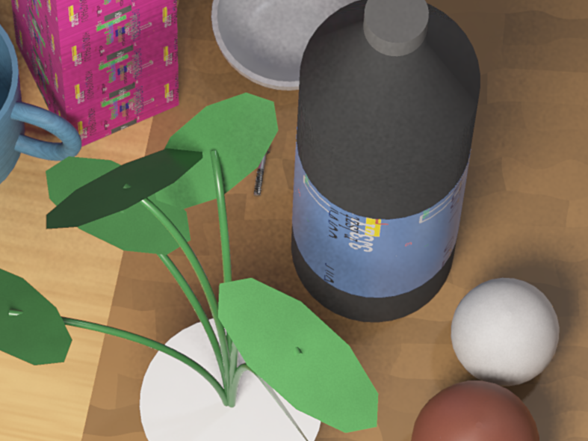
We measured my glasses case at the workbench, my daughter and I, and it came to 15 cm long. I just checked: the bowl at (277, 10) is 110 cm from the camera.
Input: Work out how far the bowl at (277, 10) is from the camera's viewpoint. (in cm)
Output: 110 cm
